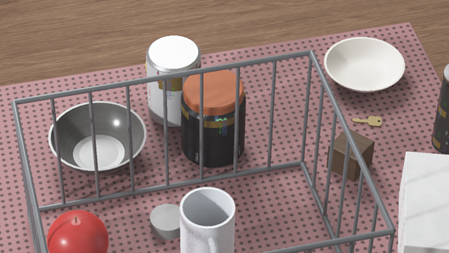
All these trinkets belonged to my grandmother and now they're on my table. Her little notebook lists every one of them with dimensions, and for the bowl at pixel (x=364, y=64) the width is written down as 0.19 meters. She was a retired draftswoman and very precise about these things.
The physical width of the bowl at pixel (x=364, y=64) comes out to 0.19 meters.
